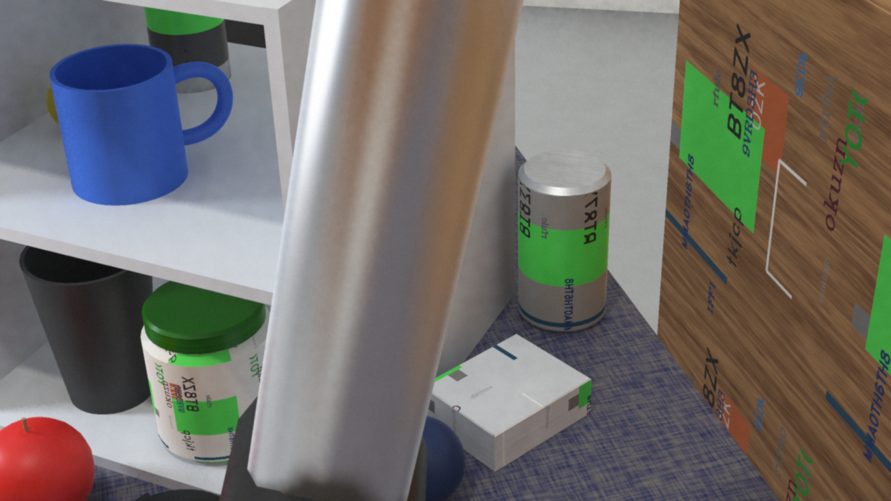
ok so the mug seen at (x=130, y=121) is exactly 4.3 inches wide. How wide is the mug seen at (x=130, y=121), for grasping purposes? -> 4.3 inches.
